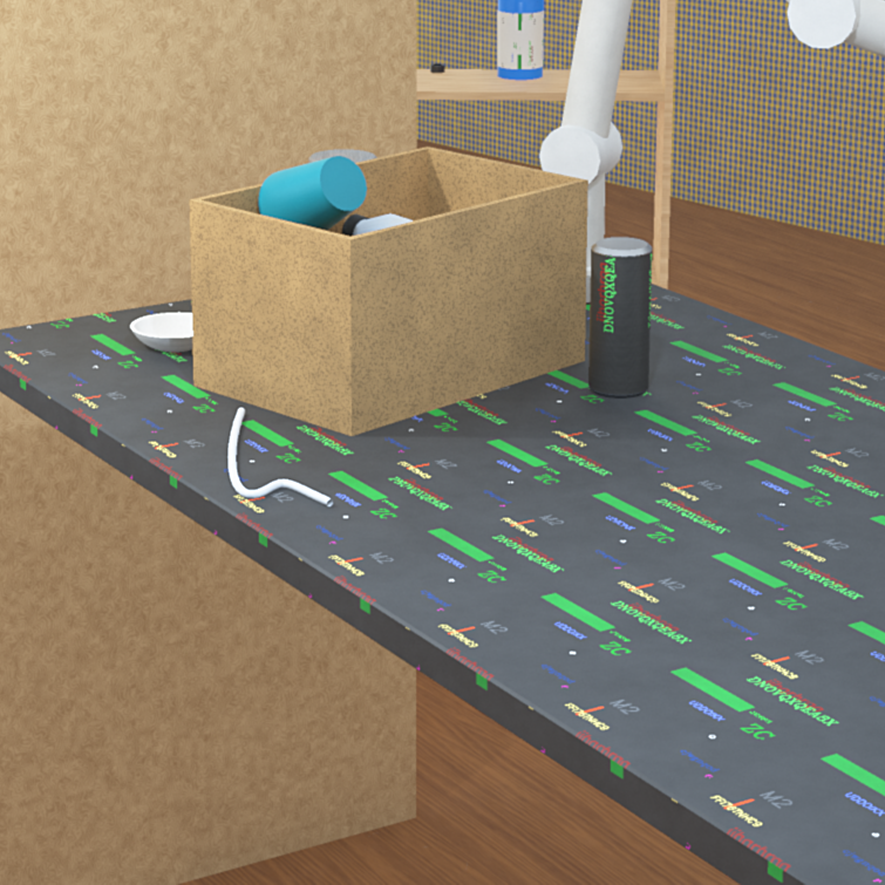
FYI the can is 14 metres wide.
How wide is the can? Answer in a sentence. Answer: That 14 metres doesn't fit this picture. I'd estimate 0.05 metres.
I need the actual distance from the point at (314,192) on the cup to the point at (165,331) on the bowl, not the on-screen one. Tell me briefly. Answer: Estimated: 0.27 metres.
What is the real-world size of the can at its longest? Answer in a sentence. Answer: I'd put the can at 0.14 metres.
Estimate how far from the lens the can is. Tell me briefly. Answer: 2.25 metres from the camera.
